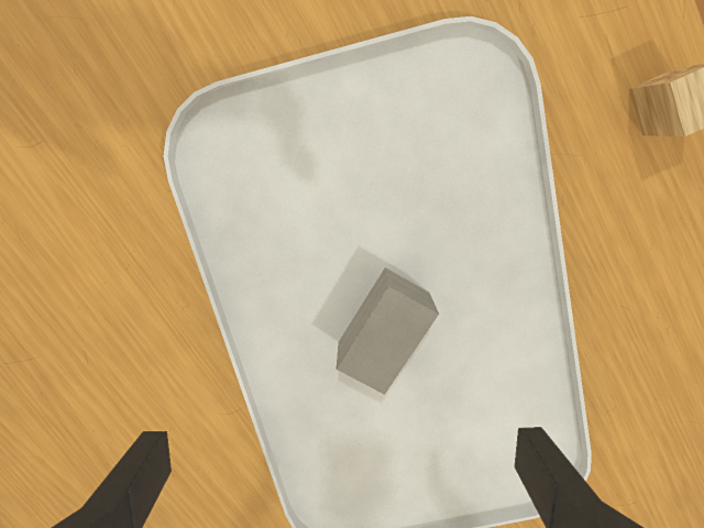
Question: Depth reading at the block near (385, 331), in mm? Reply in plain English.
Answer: The block near (385, 331) is at a depth of 251 mm.

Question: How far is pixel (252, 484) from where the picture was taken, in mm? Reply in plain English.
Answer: Pixel (252, 484) is at a depth of 322 mm.

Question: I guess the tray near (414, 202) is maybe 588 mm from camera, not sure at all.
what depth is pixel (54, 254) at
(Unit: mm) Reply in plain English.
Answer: The distance from the camera to pixel (54, 254) is 280 mm.

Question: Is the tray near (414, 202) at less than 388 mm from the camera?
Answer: Yes

